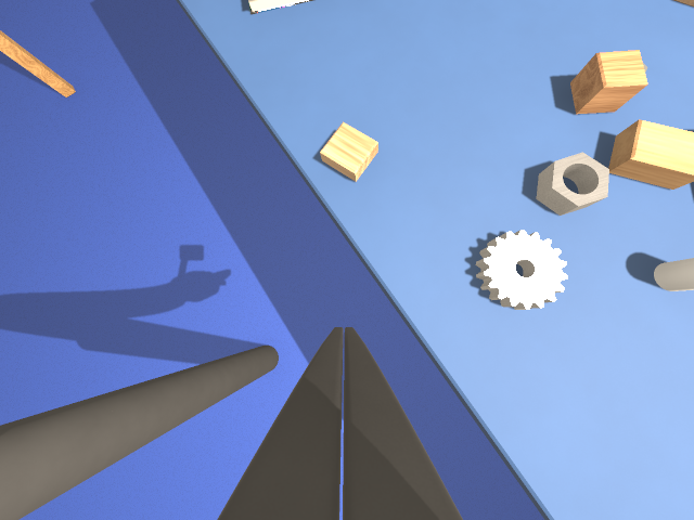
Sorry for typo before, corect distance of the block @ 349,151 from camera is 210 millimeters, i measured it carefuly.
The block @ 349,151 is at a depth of 210 millimeters.
